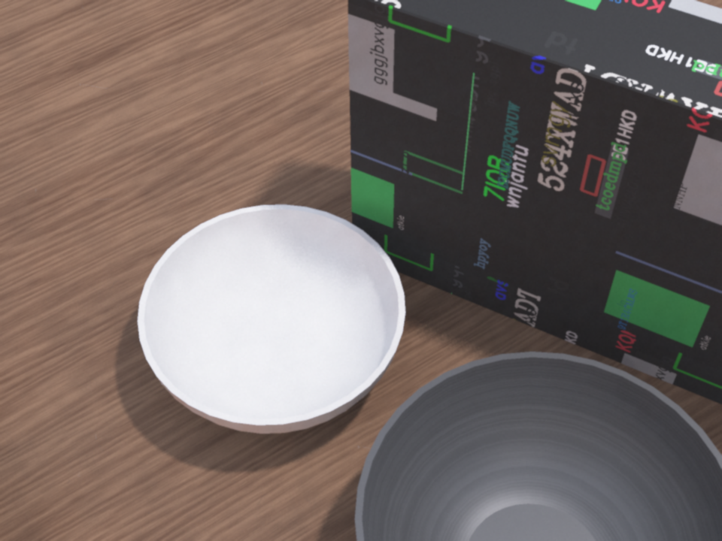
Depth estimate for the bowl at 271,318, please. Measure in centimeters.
60.1 centimeters
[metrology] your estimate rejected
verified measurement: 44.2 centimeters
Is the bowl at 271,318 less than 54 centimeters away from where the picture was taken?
Yep
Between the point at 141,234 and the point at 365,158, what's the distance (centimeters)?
11.2 centimeters
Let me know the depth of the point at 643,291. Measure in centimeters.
39.4 centimeters
